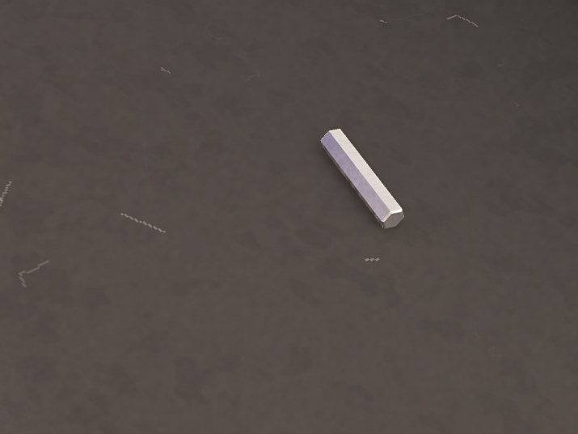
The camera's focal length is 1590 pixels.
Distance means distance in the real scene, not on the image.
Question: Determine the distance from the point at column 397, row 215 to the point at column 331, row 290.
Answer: Roughly 32 mm

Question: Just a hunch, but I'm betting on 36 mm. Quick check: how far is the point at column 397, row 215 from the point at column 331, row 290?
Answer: Roughly 32 mm

